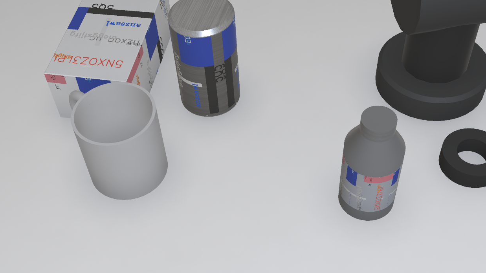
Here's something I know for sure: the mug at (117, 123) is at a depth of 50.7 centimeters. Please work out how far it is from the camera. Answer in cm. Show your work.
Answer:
Depth = 50.7 cm (from the question)
No estimate is needed, so the answer is 50.7 cm.
